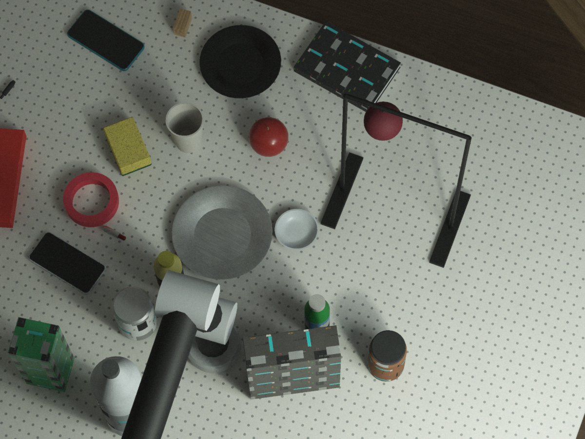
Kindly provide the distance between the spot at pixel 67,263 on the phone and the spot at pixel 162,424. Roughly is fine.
Approximately 0.6 m.

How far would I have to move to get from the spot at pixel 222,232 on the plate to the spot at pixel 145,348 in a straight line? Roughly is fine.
Approximately 0.3 m.

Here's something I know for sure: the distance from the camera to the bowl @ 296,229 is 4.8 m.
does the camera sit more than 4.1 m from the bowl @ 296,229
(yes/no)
Yes.

